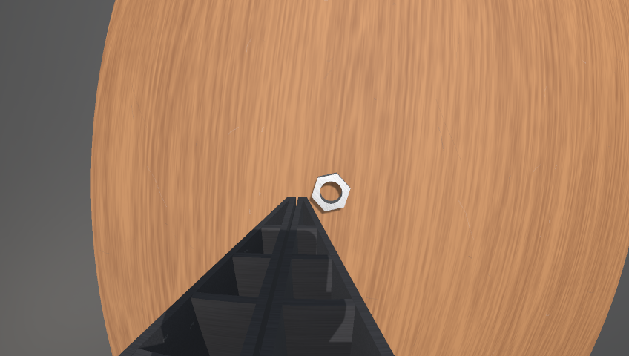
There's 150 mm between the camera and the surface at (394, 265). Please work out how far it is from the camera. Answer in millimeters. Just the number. 150
